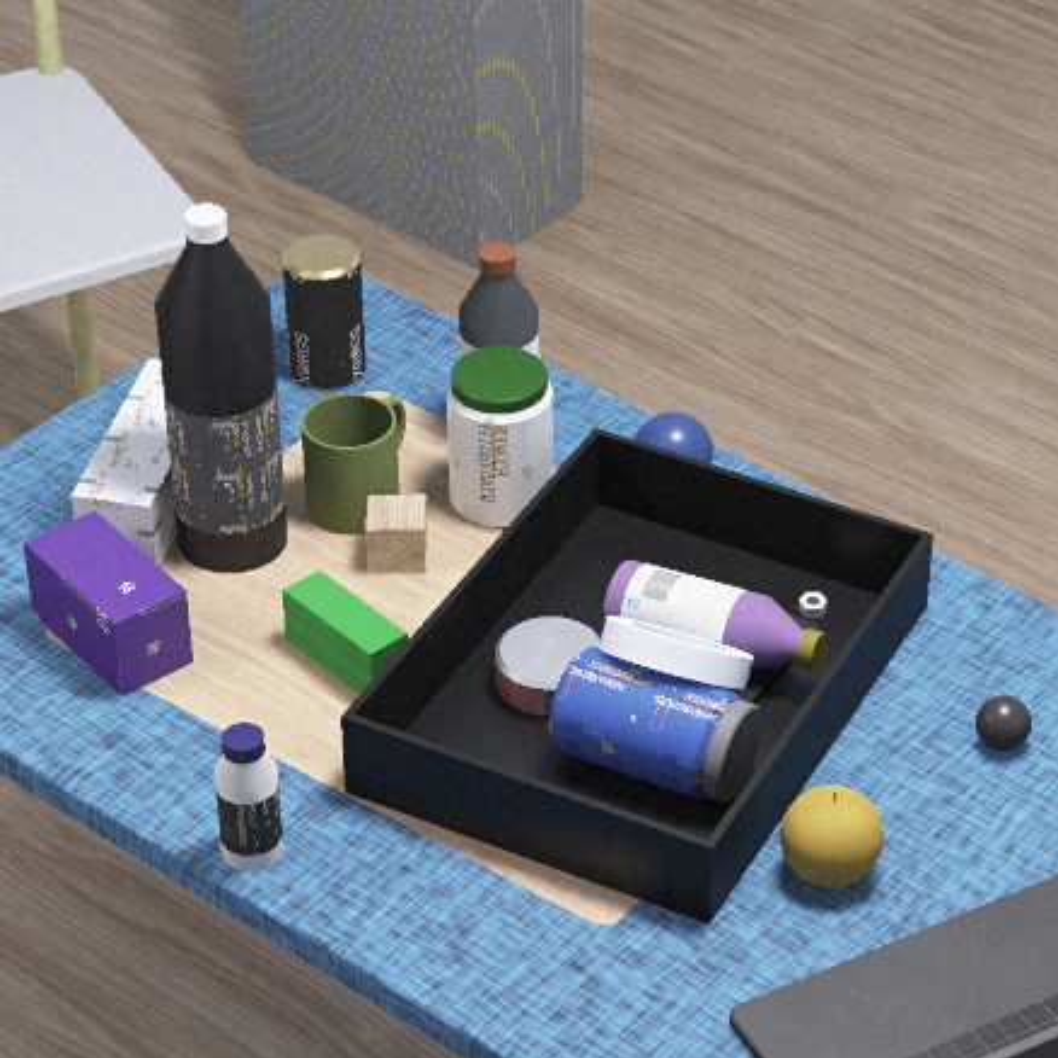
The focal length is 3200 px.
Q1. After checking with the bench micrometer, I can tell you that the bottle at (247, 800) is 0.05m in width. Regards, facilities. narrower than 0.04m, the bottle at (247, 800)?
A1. Nope

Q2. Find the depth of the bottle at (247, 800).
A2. 2.68m

